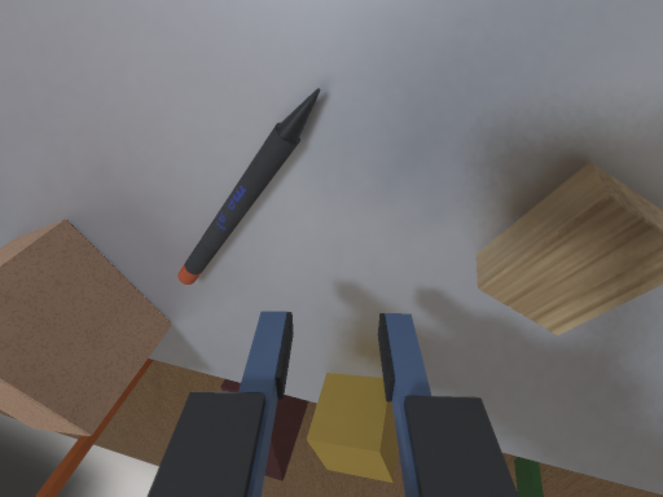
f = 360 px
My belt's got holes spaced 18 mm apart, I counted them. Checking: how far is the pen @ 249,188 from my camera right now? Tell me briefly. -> The pen @ 249,188 has a depth from the camera of 132 mm.
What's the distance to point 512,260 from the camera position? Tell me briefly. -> Point 512,260 has a depth from the camera of 113 mm.
